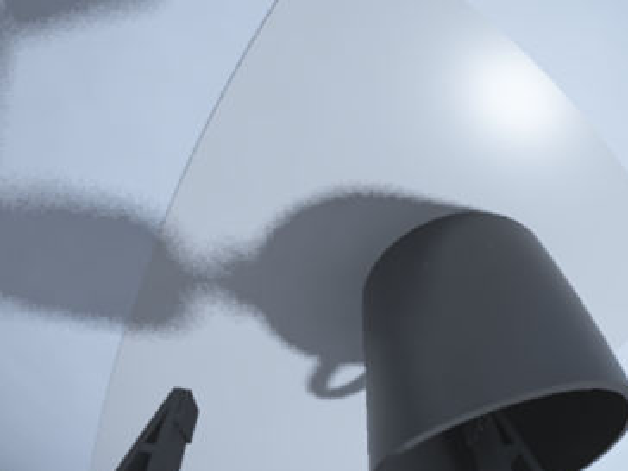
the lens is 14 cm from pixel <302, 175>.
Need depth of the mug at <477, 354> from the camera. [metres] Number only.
0.088

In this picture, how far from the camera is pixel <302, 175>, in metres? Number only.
0.14

